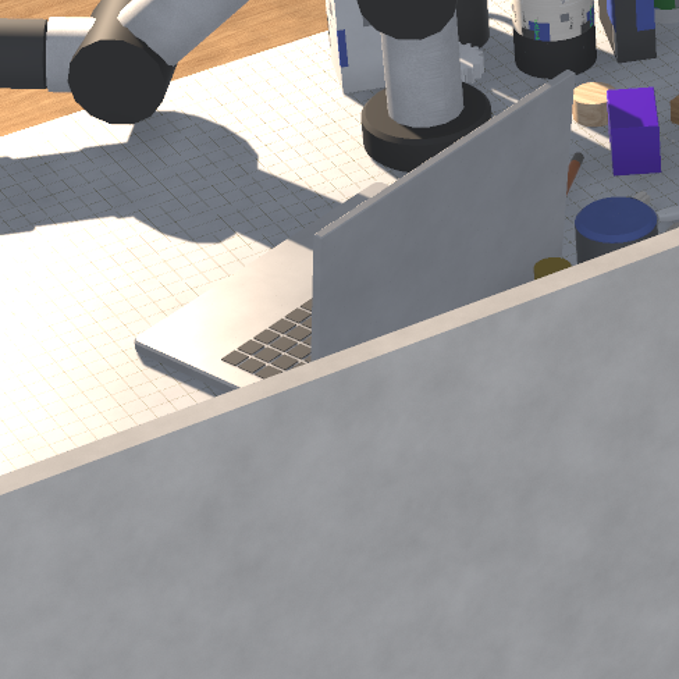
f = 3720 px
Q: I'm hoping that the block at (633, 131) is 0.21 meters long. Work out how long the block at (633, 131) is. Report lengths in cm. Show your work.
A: Distance ~ 327.2 cm
Edges: (631, 89), (637, 173)
Size in pixels = sqrt((637 - 631)**2 + (173 - 89)**2) = 84 px
True size = distance * size in pixels / focal length = 327.2 * 84 / 3720 = 7.4 cm
